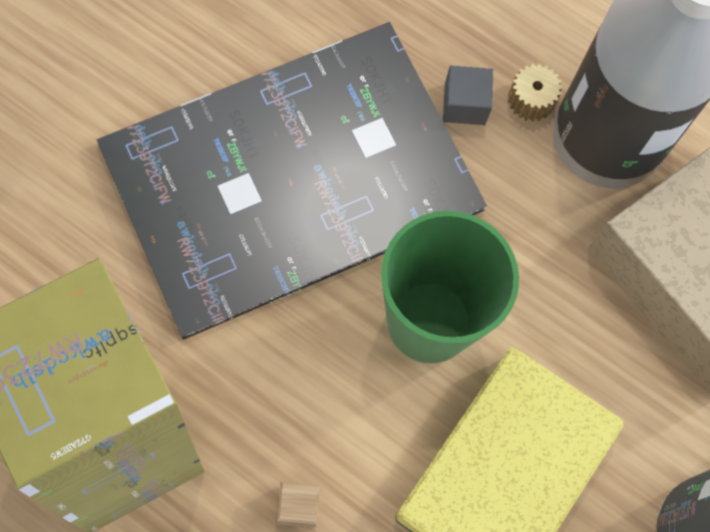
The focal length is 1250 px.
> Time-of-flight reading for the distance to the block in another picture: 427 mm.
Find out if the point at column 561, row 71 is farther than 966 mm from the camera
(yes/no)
no
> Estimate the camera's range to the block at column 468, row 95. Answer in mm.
742
